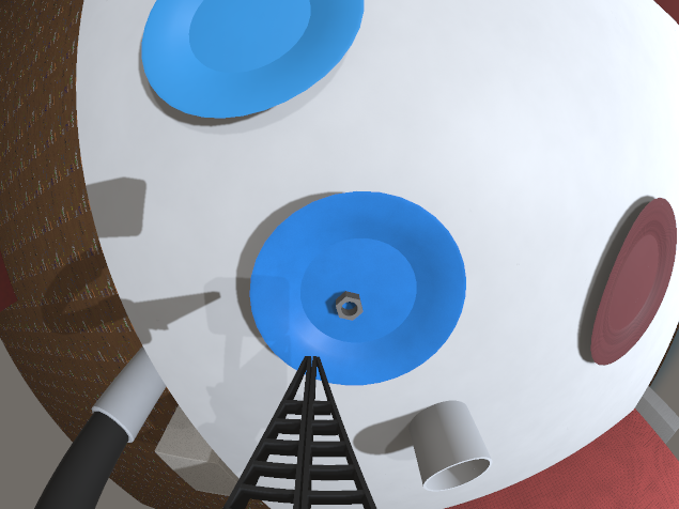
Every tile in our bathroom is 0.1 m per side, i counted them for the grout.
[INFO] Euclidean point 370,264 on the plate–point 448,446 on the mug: 0.203 m
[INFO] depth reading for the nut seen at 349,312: 0.215 m
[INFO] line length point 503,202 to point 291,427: 0.218 m
